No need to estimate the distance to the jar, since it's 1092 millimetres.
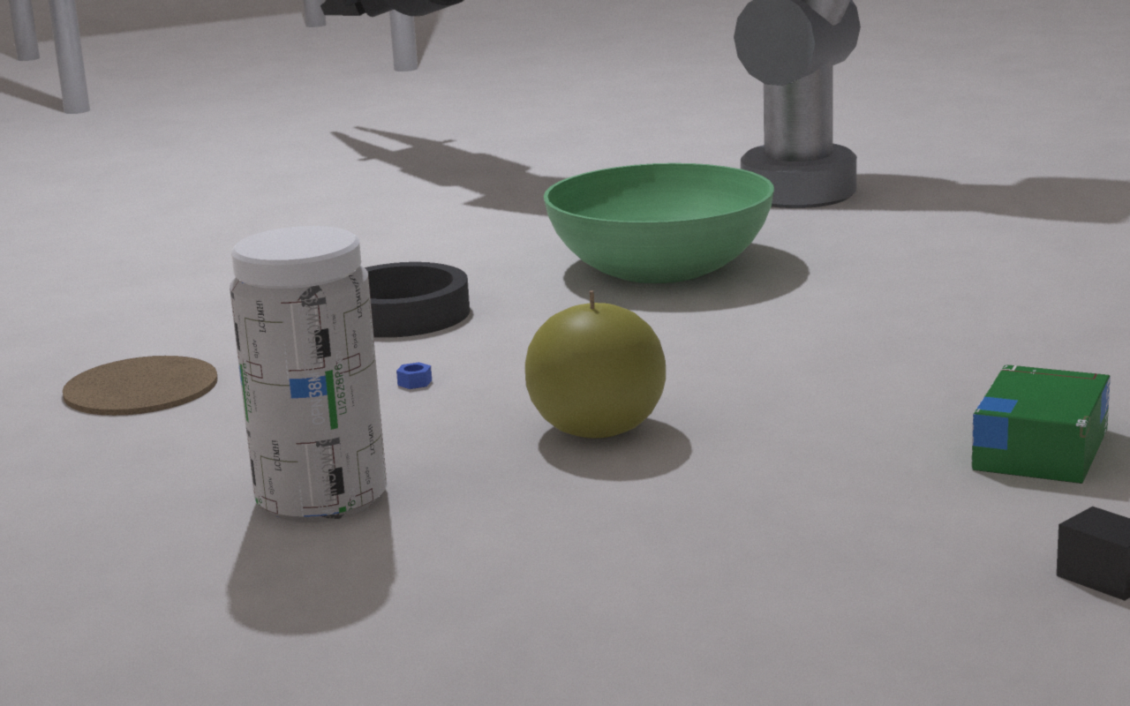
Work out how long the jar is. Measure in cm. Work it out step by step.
Depth ~ 109.2 cm (your figure)
Edges: (293, 226), (320, 521)
Size in pixels = sqrt((320 - 293)**2 + (521 - 226)**2) = 296 px
Focal length ~ 1830 px
Real size = depth * size in pixels / focal length = 109.2 * 296 / 1830 = 17.7 cm
